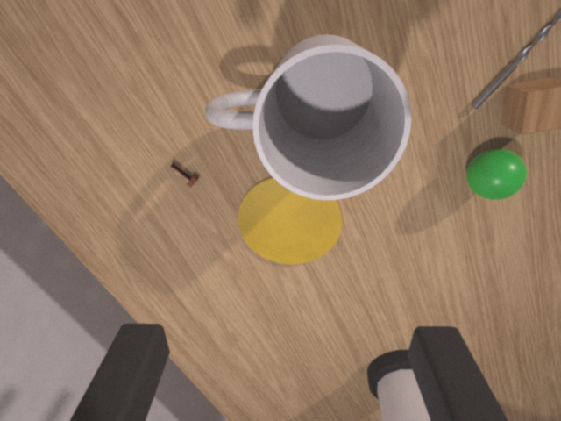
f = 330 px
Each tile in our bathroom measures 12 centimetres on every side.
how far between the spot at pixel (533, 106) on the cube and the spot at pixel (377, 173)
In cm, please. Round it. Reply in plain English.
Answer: About 13 centimetres.
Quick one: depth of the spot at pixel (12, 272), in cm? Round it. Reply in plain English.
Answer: Approximately 50 centimetres.
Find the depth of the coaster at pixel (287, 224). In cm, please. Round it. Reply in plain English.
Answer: It's 32 centimetres away.
